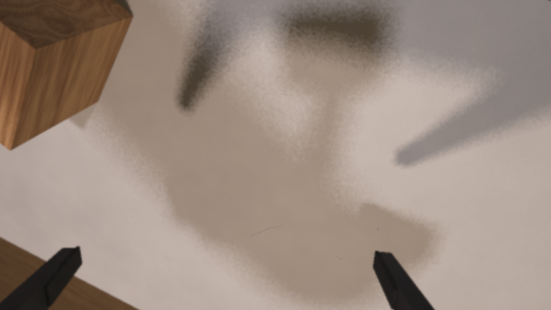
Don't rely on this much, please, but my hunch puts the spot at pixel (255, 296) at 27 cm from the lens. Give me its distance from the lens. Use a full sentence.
Measured from the camera, the spot at pixel (255, 296) is 26.1 cm away.

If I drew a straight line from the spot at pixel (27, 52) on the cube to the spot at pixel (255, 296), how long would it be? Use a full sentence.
As the crow flies, the spot at pixel (27, 52) on the cube to the spot at pixel (255, 296) is 19.1 cm.

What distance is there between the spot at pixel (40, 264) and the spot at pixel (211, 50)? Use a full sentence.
As the crow flies, the spot at pixel (40, 264) to the spot at pixel (211, 50) is 248.8 cm.

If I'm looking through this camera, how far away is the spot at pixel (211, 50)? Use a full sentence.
The distance between the lens and the spot at pixel (211, 50) is 18.4 cm.

